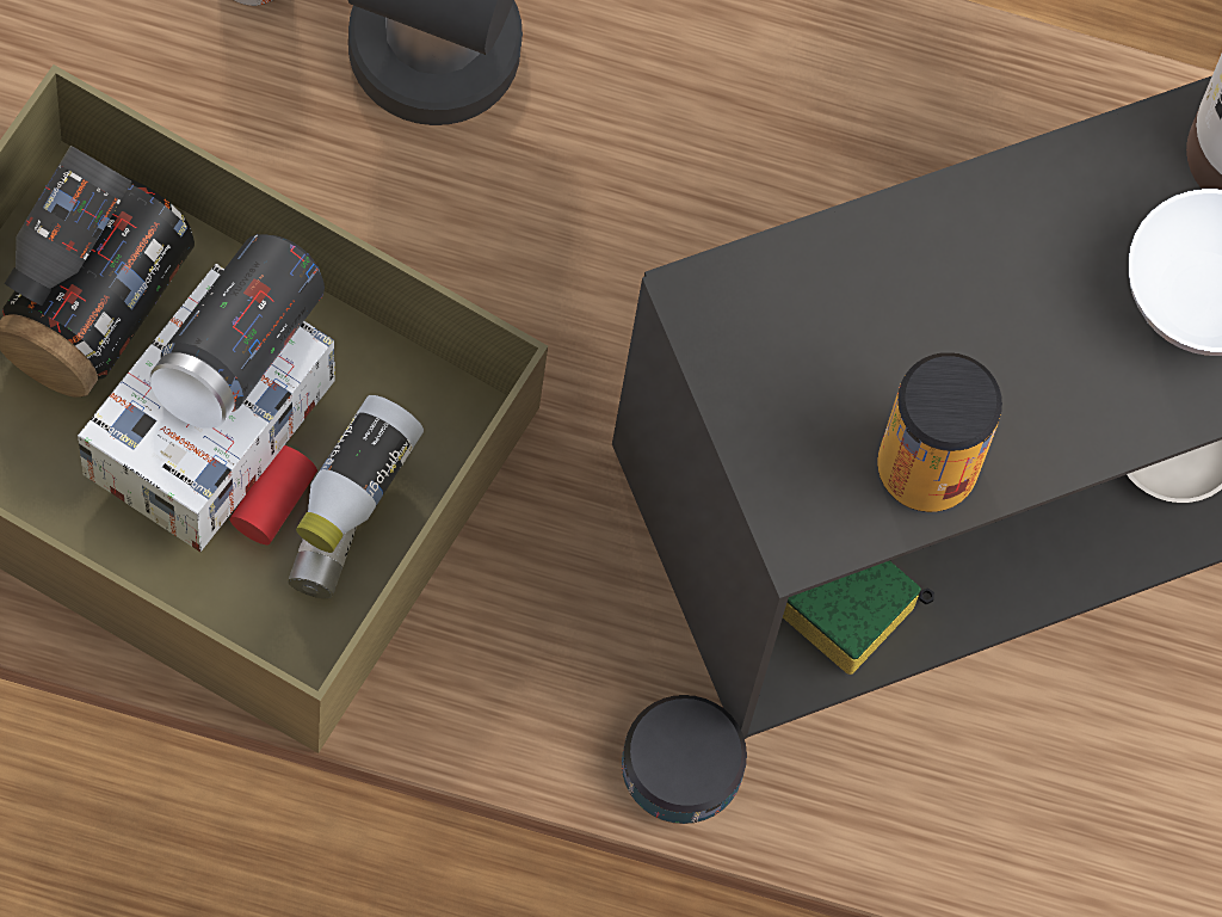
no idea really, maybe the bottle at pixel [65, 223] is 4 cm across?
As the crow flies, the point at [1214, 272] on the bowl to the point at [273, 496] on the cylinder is 68 cm.
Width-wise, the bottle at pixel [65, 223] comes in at 5 cm.
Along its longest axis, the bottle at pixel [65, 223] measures 11 cm.
